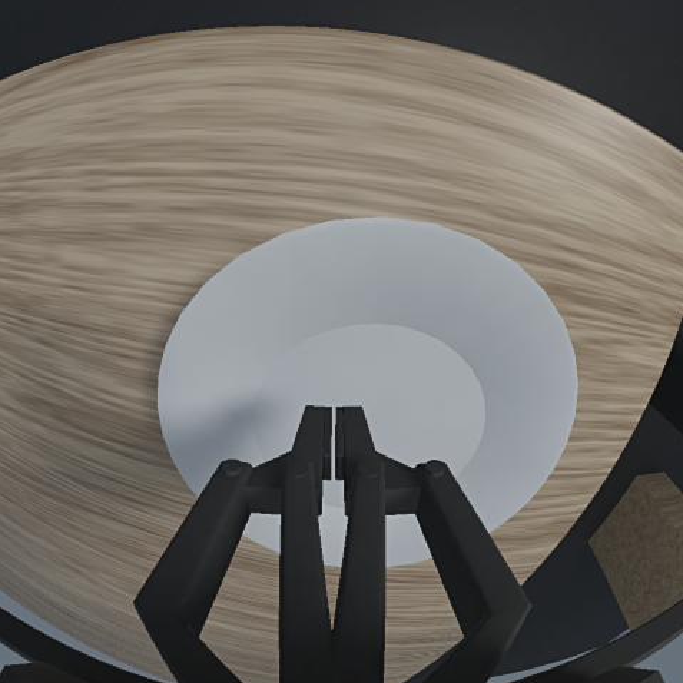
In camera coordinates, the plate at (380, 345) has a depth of 5 inches.
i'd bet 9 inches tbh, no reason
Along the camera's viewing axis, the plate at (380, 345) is 5 inches out.
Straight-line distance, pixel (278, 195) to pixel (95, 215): 3 inches.
